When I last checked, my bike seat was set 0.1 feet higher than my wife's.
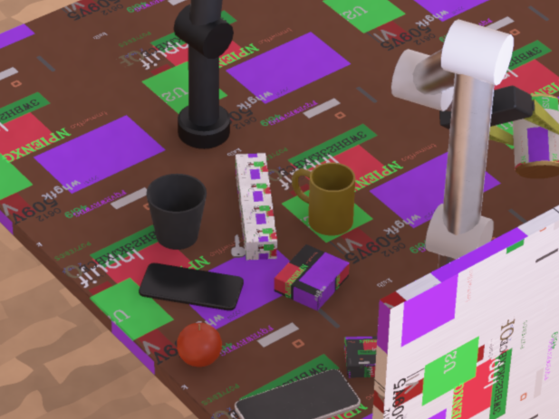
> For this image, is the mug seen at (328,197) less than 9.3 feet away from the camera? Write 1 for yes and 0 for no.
0
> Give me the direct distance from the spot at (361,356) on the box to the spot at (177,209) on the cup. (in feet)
Around 1.3 feet
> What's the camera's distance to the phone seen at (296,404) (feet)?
Around 11.1 feet
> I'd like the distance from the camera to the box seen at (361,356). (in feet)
Around 11.3 feet
